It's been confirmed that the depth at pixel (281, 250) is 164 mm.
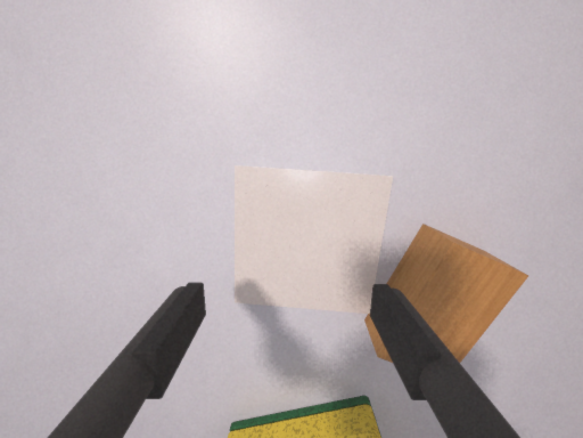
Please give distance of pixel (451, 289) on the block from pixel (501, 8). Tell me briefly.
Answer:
145 mm
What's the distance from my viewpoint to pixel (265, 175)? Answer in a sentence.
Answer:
It's 151 mm away.
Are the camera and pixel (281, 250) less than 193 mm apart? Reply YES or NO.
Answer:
YES
